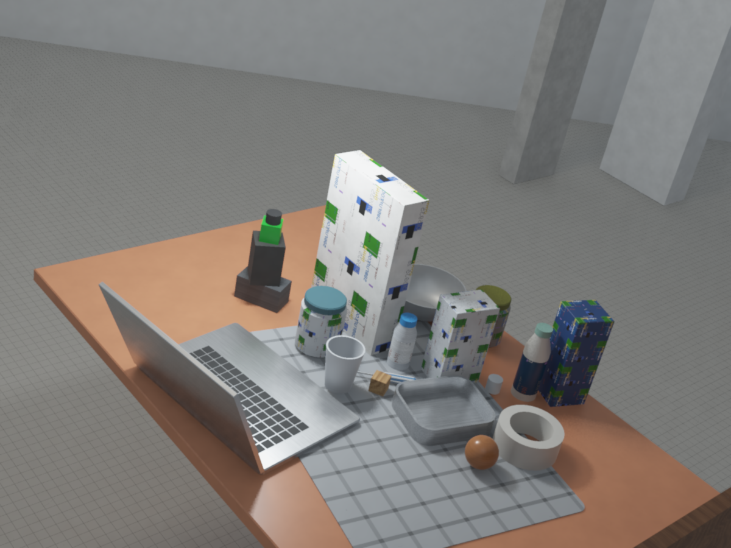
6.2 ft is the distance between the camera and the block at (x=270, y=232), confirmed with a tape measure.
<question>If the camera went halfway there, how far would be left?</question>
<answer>3.1 ft</answer>
